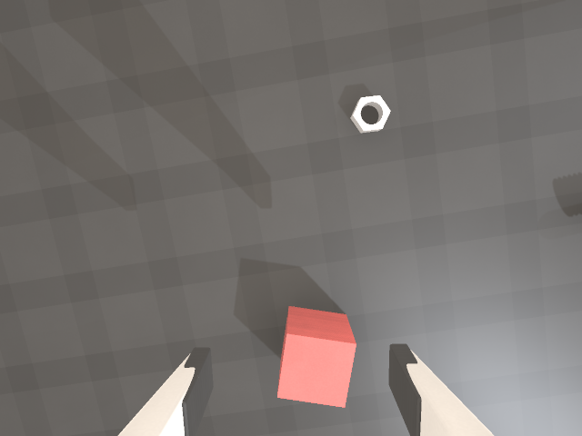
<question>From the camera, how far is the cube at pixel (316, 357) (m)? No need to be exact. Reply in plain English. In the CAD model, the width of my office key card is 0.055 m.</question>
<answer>The distance from the camera to the cube at pixel (316, 357) is 0.15 m.</answer>
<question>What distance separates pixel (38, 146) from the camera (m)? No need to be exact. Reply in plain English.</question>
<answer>The distance from the camera to pixel (38, 146) is 0.18 m.</answer>
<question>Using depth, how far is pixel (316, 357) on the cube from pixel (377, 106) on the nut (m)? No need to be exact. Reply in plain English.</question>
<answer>The distance from pixel (316, 357) on the cube to pixel (377, 106) on the nut is 0.13 m.</answer>
